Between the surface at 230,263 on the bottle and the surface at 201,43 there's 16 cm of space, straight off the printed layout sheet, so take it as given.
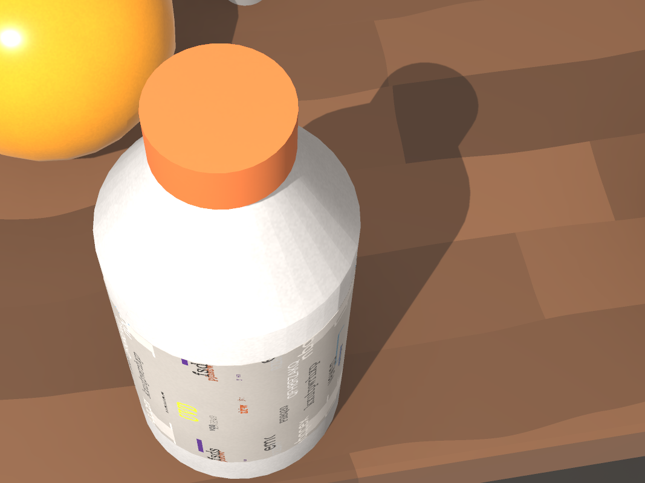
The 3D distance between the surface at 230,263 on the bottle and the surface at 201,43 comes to 16 cm.
